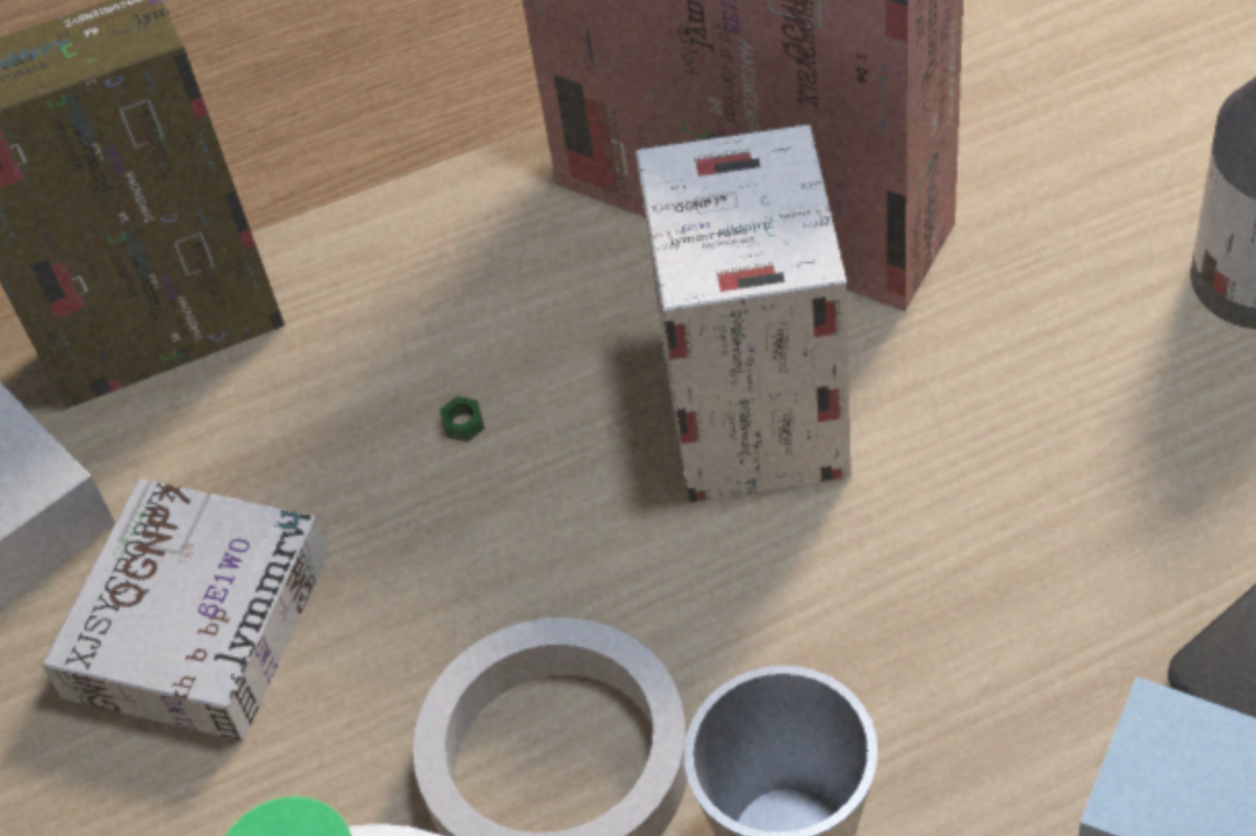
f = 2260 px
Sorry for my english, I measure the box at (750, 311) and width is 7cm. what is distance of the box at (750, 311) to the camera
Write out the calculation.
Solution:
Actual size = 7.0 cm (as stated)
Edge pixels: (662, 326), (845, 299)
Size in the image = √((845 − 662)² + (326 − 299)²) = 185 px
Distance from the camera = focal length × actual size ÷ size in the image = 2260 × 7.0 ÷ 185 = 85.5 cm
